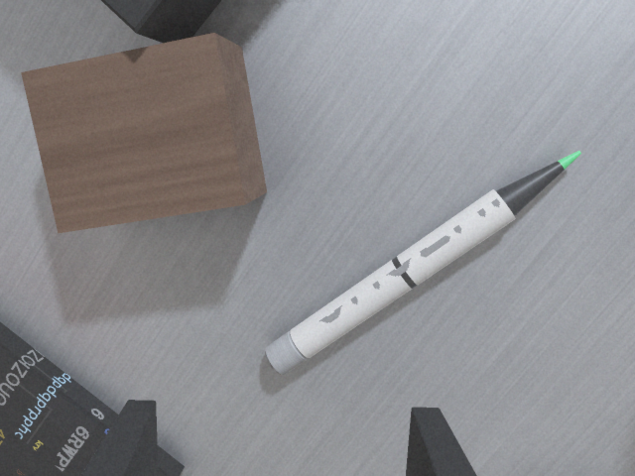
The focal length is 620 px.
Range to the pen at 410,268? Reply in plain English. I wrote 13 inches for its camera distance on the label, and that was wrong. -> Estimated at 7 inches.
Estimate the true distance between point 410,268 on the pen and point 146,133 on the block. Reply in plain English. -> I'd say 3 inches.
